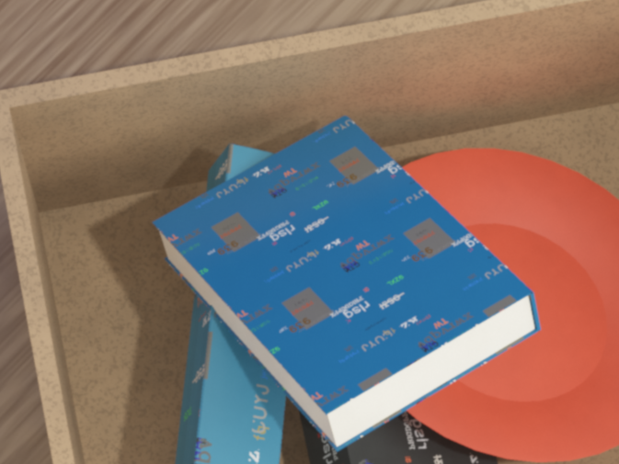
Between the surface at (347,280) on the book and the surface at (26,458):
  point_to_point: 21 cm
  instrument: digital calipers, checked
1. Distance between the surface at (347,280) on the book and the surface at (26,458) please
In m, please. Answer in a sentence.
It comes to 0.21 m.
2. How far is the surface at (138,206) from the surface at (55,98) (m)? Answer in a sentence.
I get 0.14 m.
